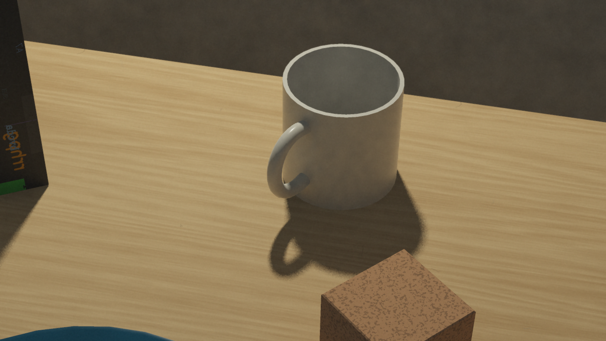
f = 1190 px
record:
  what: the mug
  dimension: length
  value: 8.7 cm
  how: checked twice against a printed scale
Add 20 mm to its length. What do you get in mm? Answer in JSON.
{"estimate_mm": 107}
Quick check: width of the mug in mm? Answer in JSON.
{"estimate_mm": 61}
